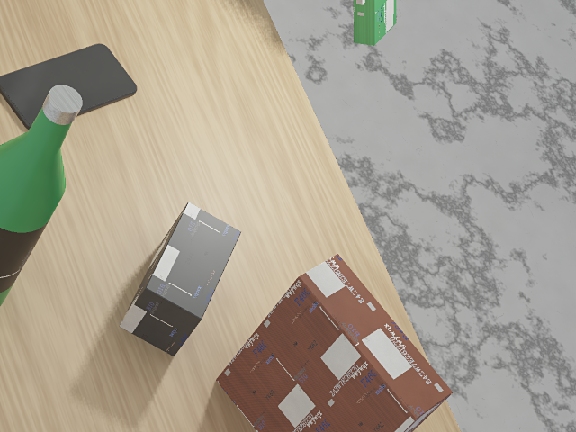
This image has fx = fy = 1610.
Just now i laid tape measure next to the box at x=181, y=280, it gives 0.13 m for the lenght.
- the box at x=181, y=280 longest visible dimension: 0.13 m
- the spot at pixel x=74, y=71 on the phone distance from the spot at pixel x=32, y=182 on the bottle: 0.35 m
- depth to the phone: 1.59 m
